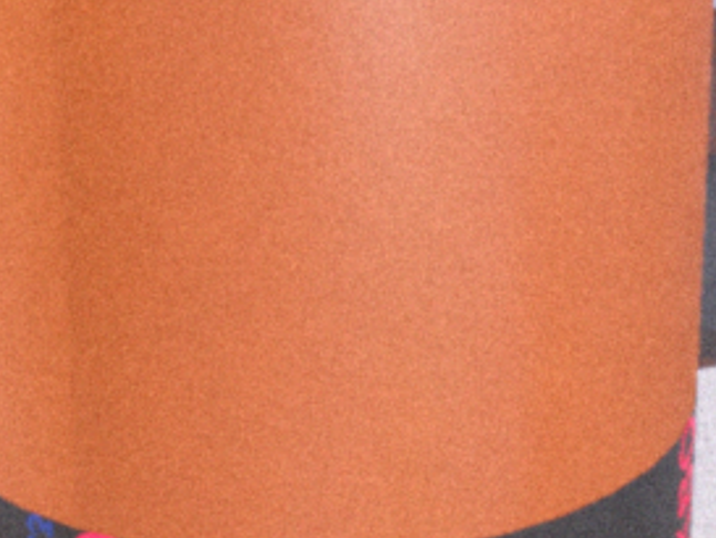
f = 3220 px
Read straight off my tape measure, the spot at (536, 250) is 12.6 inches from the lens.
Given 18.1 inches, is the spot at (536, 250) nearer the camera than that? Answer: Yes.
